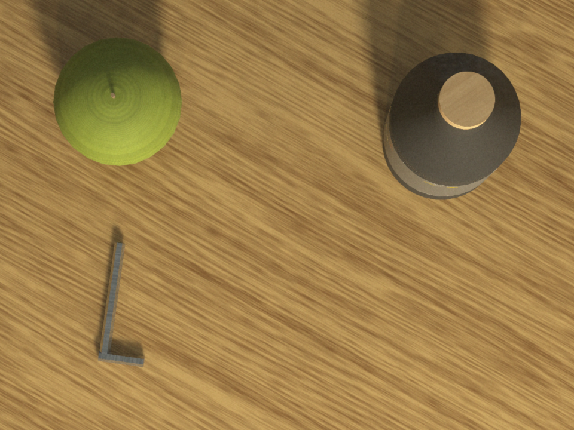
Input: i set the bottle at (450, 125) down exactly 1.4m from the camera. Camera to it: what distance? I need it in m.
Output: 1.4
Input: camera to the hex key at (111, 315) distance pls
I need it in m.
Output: 1.6
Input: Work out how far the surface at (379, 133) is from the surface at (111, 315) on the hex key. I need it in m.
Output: 0.2
